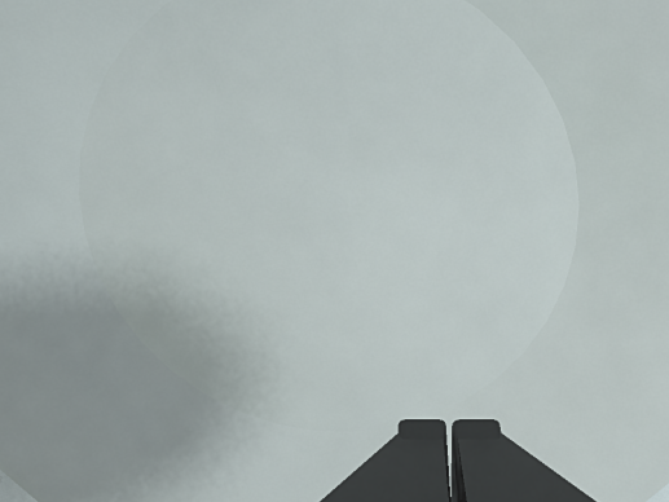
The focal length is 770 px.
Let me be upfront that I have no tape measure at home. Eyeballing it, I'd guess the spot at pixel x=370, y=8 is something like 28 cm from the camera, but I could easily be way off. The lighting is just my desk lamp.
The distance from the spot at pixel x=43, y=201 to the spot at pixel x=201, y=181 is 5 cm.
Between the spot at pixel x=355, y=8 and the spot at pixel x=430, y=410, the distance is 13 cm.
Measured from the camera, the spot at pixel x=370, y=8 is 21 cm away.
